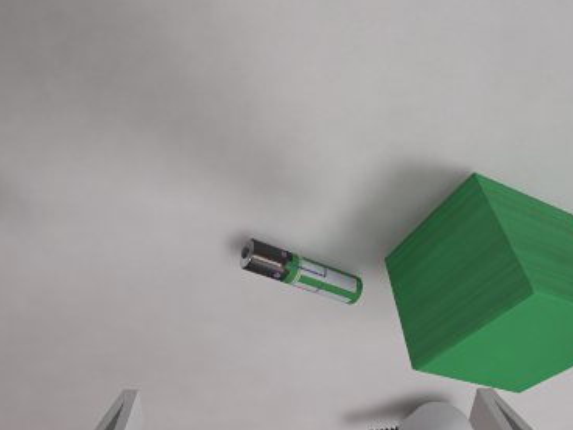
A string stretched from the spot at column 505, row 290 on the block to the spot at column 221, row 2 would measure 93 mm.
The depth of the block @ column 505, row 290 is 113 mm.
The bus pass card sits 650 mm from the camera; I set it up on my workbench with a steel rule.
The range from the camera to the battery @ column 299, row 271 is 151 mm.
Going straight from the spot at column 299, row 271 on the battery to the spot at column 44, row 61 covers 92 mm.
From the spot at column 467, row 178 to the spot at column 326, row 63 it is 57 mm.
